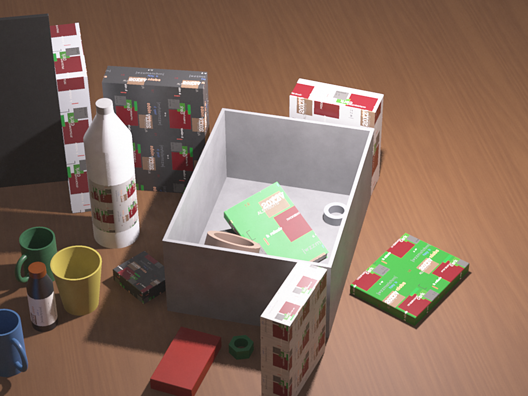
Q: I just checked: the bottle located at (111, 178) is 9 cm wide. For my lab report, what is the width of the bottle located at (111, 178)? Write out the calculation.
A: Real span ≈ 9.0 cm (your figure)
Answer: 9.0 cm
